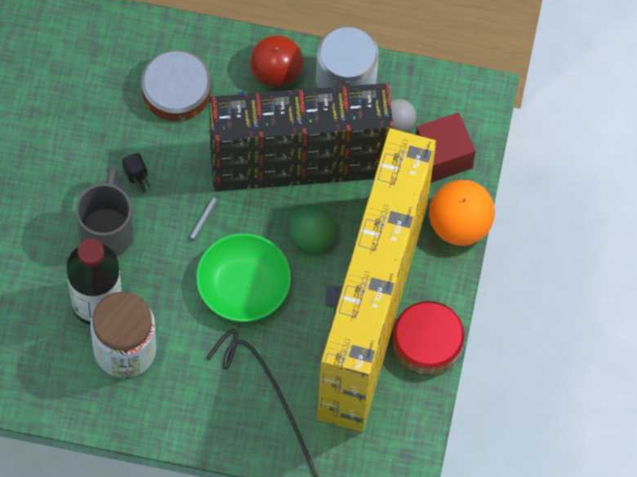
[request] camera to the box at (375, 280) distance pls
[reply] Maybe 372 centimetres.
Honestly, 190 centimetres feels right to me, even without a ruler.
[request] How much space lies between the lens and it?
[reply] I'd say 372 centimetres.
